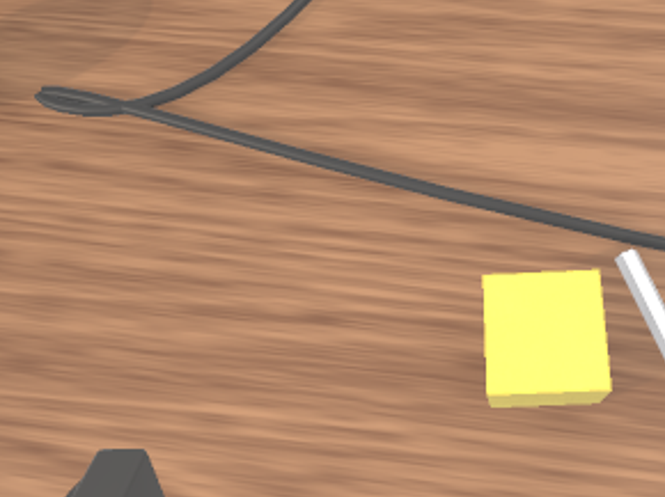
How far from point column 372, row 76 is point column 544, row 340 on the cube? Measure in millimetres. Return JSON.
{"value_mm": 117}

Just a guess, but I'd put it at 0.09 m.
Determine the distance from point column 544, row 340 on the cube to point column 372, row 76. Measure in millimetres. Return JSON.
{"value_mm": 117}

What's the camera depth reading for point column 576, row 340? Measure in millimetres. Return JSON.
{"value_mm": 173}

